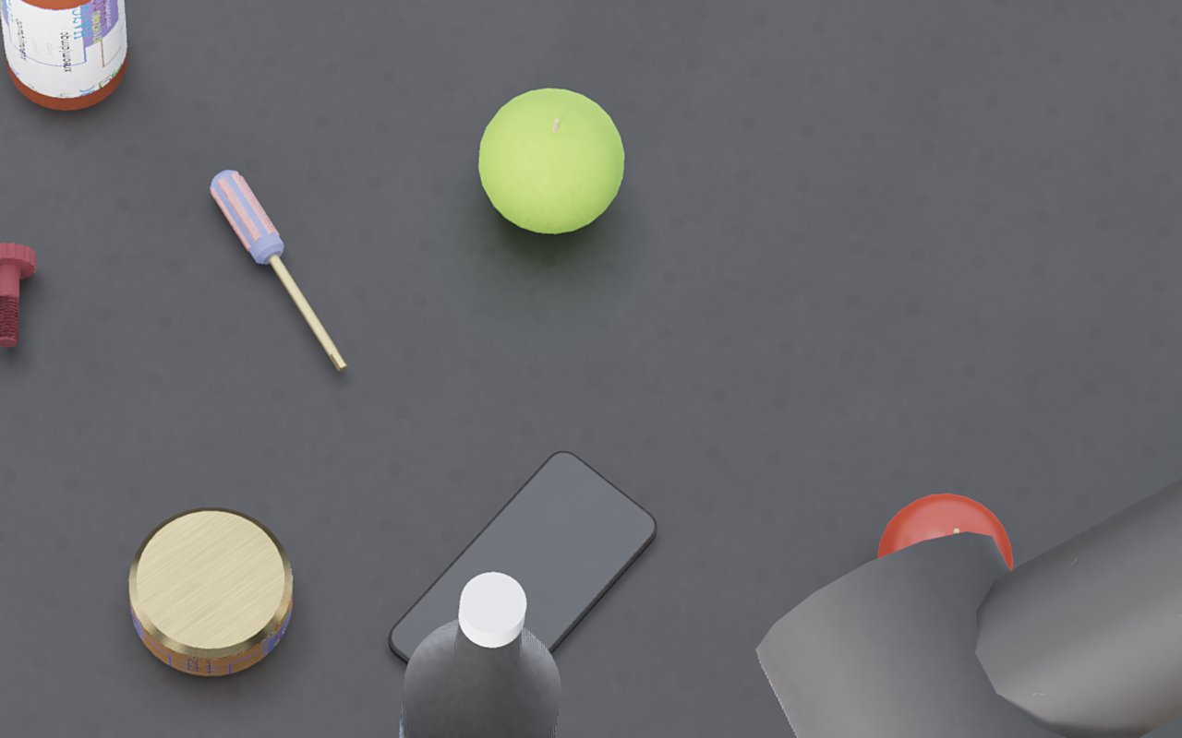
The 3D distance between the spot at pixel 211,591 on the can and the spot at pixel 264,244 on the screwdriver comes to 0.21 meters.
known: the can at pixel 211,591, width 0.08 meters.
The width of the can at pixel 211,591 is 0.08 meters.
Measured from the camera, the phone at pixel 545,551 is 2.14 meters away.
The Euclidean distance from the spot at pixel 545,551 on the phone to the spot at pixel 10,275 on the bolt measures 0.31 meters.
